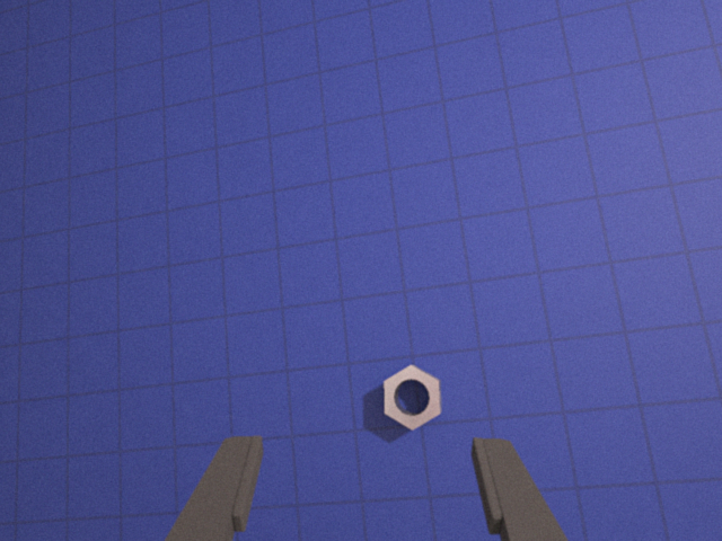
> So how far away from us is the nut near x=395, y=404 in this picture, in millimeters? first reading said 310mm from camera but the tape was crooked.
249mm
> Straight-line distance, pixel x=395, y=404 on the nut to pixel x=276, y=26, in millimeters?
228mm
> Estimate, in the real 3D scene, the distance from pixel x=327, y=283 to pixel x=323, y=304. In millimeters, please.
12mm
